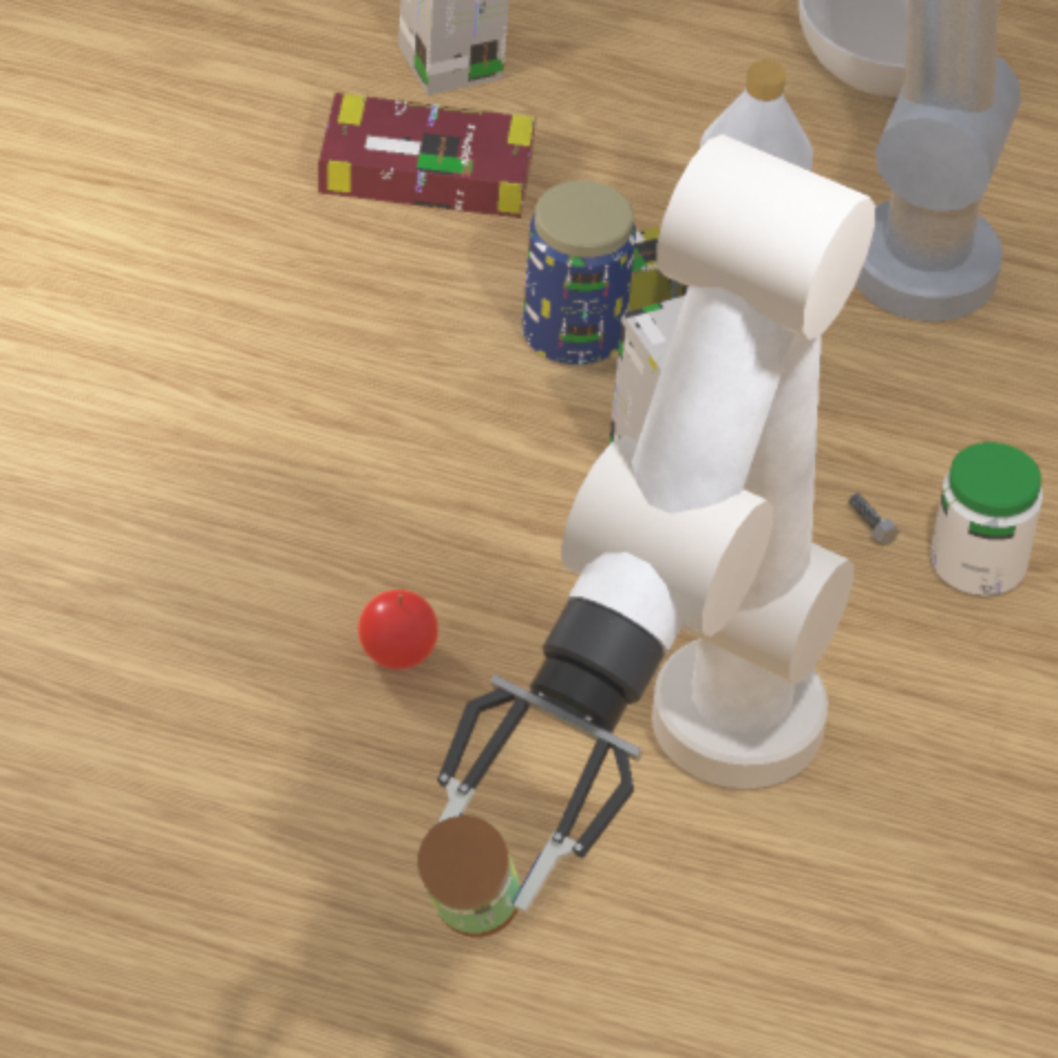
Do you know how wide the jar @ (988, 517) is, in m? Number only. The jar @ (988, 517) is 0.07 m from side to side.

0.07

